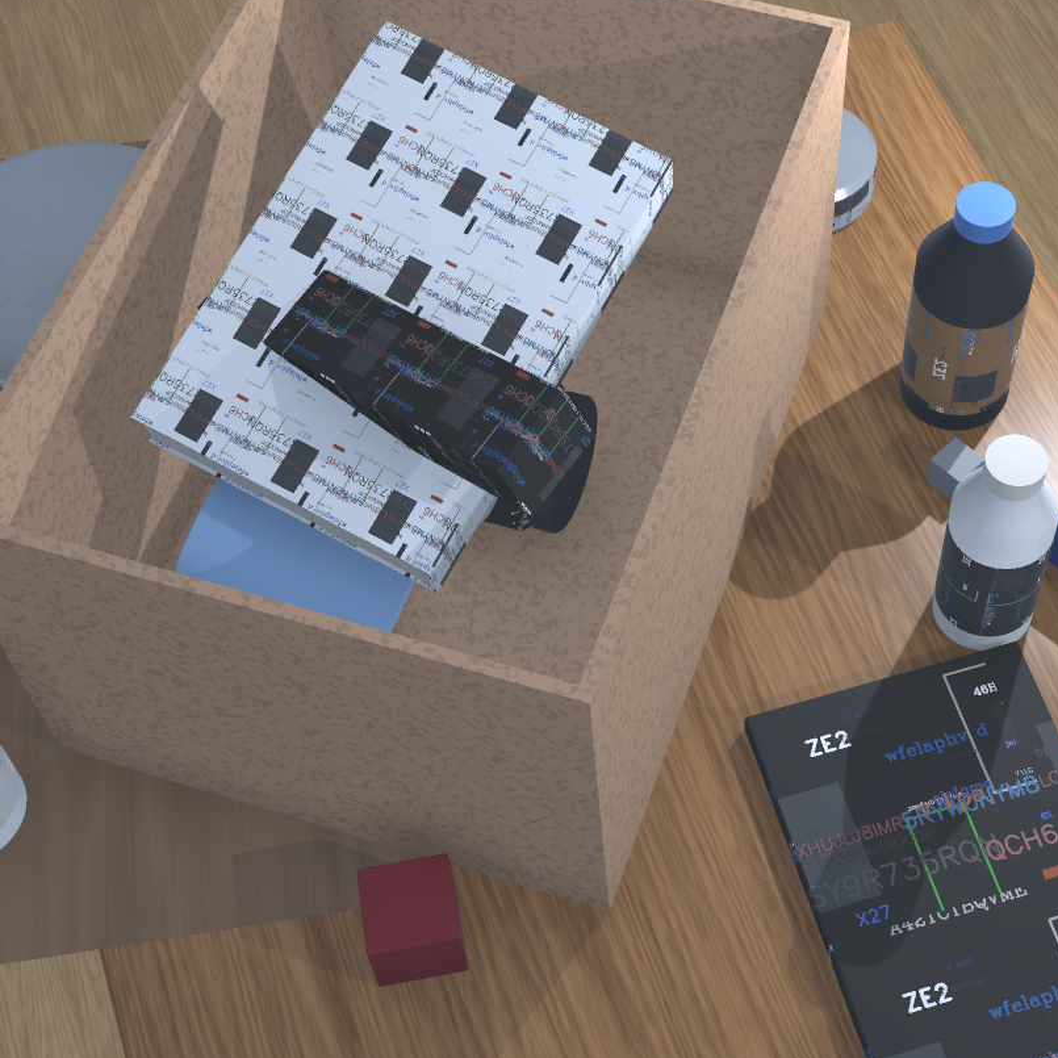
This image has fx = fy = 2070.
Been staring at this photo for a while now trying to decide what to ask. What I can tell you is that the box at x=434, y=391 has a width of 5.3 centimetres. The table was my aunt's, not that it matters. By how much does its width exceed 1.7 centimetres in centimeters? 3.6 centimetres
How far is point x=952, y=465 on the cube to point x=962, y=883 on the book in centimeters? 24.1 centimetres
